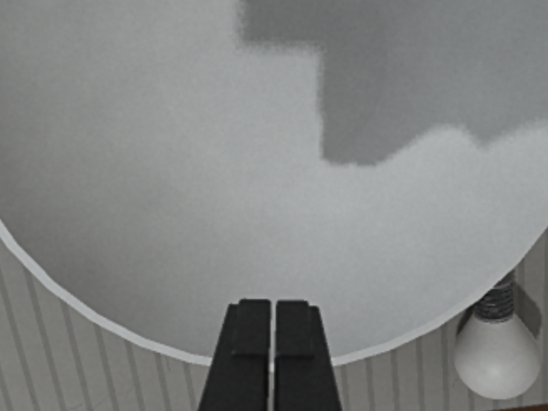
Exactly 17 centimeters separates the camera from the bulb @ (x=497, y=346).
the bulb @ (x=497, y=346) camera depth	17 centimeters.
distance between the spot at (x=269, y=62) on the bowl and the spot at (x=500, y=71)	6 centimeters.
